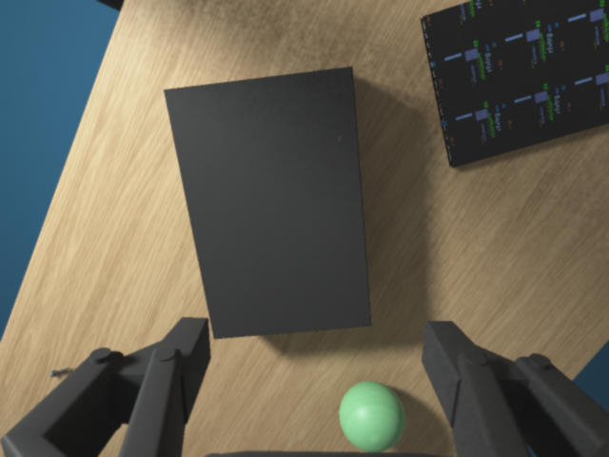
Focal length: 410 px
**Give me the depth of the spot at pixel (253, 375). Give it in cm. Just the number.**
44.9

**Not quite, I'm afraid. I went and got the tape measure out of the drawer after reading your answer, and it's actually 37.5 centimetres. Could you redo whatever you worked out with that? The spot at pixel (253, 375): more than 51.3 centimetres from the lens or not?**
No

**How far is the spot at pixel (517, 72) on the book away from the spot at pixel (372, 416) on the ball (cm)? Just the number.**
27.8

